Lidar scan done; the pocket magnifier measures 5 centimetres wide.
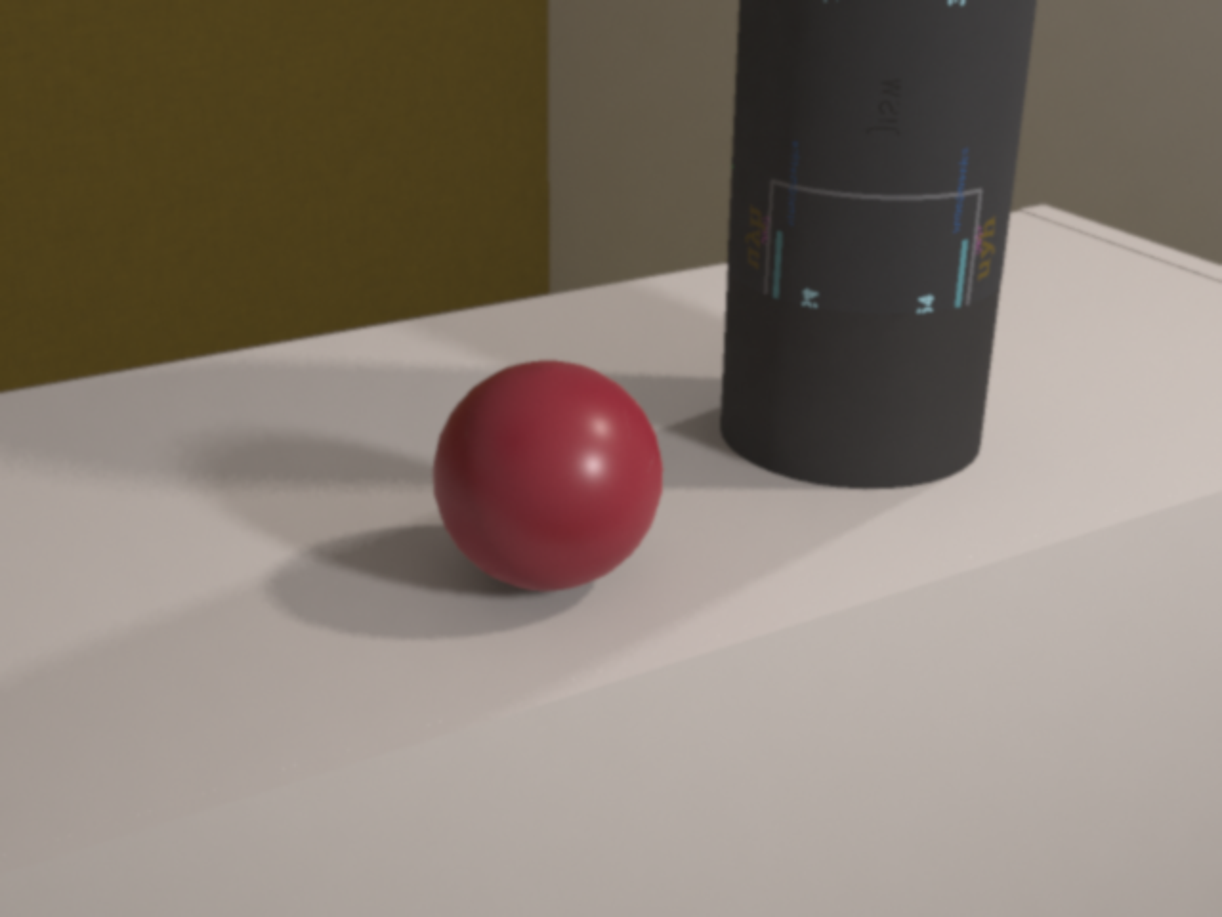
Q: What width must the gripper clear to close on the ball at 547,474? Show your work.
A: Distance ≈ 28.2 cm
Endpoints: (434, 474), (661, 474)
Apparent size = 661 − 434 = 227 px
Focal length ≈ 1570 px
Physical size = distance × apparent size / focal length = 28.2 × 227 / 1570 = 4.1 cm
